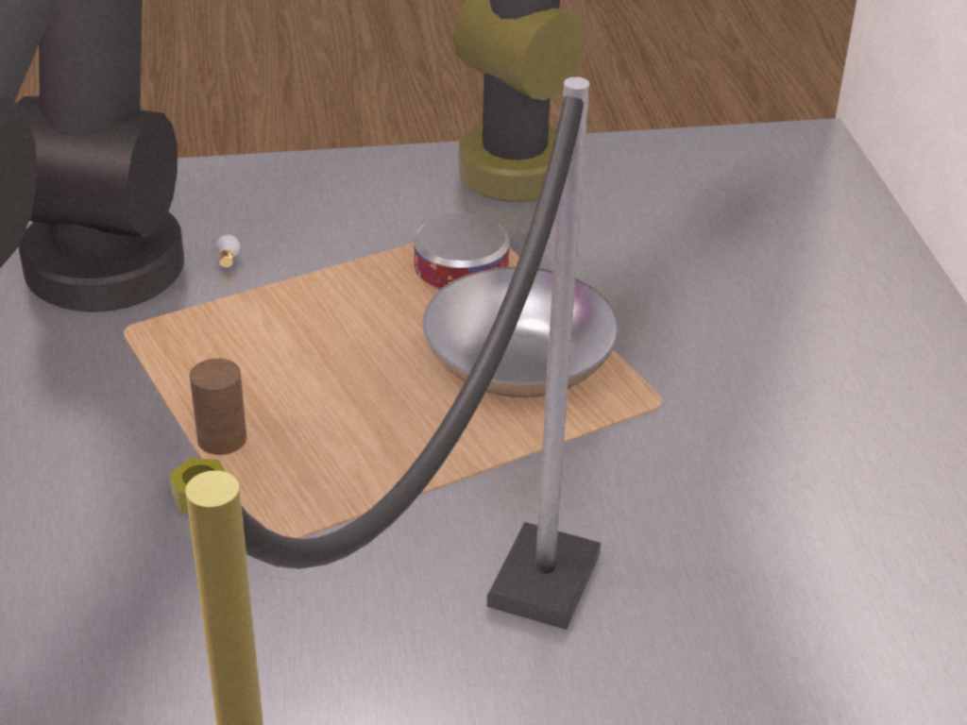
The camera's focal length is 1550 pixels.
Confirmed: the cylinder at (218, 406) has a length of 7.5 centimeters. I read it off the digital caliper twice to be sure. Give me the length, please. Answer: 7.5 centimeters, going by the figure you gave.
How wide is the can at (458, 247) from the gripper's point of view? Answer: 8.6 centimeters wide.
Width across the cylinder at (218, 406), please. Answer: 3.7 centimeters
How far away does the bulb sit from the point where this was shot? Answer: The camera is 139.9 centimeters from the bulb.
